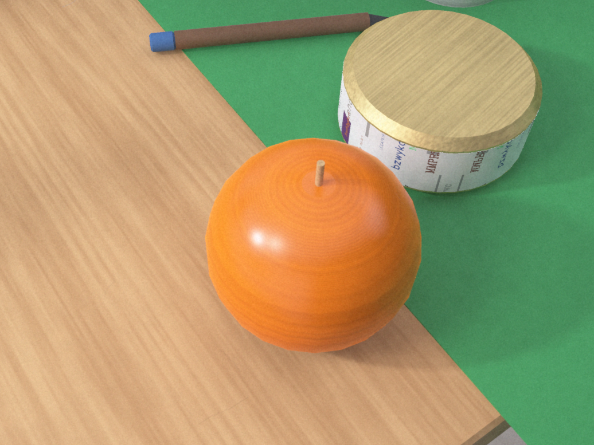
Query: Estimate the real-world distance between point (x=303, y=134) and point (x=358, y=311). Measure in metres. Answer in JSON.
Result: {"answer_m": 0.127}
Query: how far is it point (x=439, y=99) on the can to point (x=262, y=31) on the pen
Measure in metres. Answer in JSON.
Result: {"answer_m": 0.106}
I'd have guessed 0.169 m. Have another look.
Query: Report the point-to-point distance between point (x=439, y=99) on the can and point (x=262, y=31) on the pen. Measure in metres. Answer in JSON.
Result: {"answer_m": 0.106}
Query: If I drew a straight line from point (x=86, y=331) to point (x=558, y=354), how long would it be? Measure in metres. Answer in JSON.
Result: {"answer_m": 0.178}
